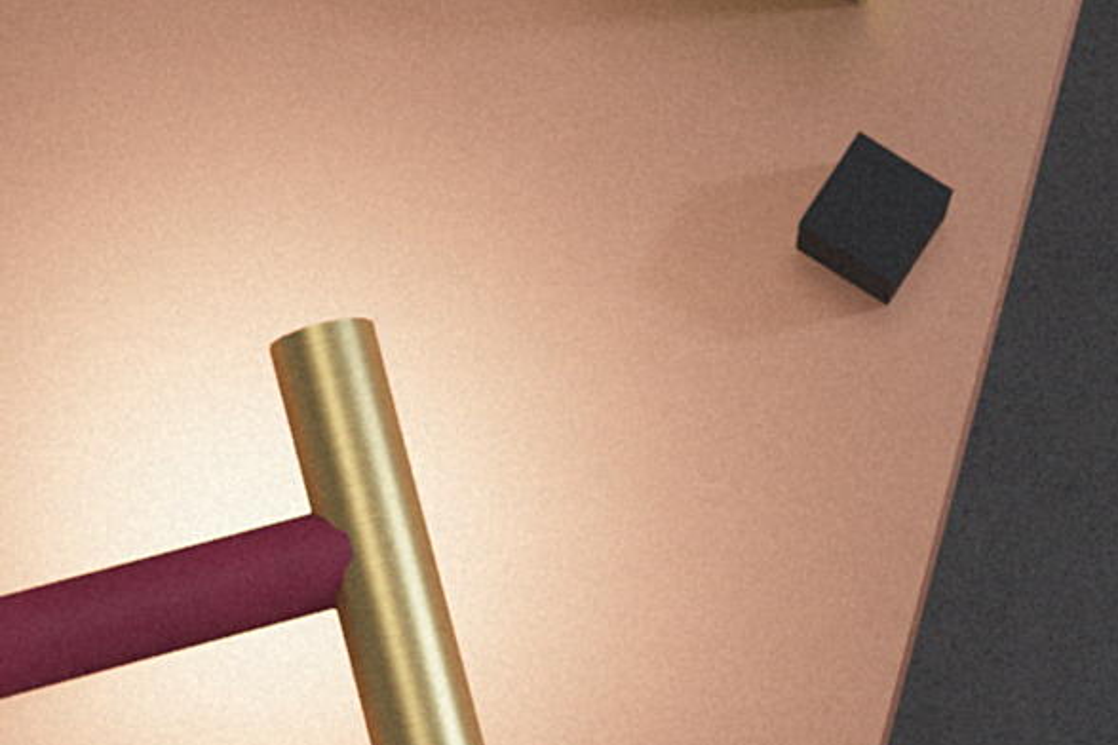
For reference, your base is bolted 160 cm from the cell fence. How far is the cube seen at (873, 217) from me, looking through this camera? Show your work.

Physical size ≈ 2.9 cm
Edges: (824, 186), (923, 250)
Apparent size = √((923 − 824)² + (250 − 186)²) = 118 px
Focal length ≈ 3280 px
Depth = focal length × physical size / apparent size = 3280 × 2.9 / 118 = 80.6 cm
